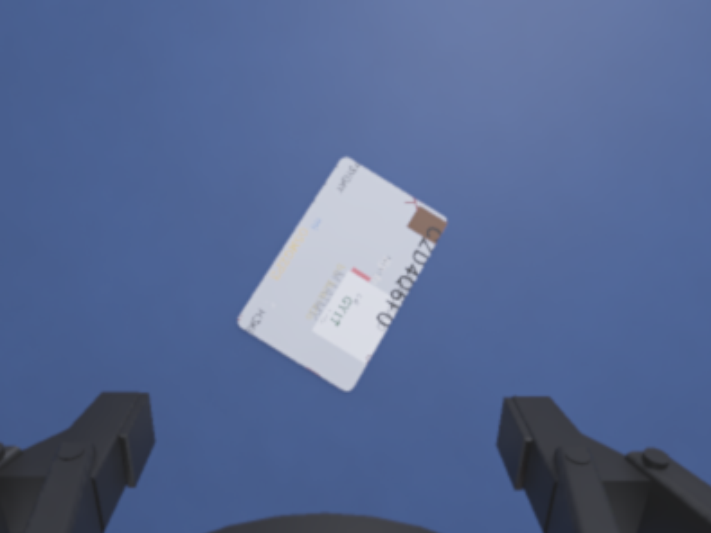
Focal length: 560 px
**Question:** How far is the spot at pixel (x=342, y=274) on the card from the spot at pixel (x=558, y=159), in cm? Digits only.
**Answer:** 11.5

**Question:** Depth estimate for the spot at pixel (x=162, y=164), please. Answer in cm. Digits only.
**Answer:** 23.2

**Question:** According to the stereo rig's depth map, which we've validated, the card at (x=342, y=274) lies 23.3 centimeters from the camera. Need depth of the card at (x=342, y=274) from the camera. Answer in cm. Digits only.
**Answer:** 23.3

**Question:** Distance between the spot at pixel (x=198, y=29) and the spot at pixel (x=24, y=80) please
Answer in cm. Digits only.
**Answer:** 7.6

